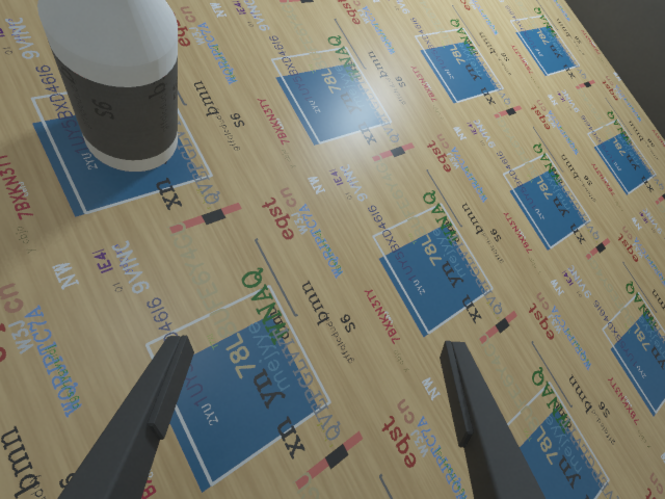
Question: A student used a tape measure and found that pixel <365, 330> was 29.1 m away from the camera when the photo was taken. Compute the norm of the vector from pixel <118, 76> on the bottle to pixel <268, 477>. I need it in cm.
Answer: approximately 24cm

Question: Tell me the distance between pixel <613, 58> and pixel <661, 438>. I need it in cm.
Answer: approximately 52.8cm

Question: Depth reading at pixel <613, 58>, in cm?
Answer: approximately 57.7cm

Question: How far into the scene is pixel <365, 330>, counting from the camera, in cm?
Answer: 29.1 m can't be right. It looks like about 29.1cm.

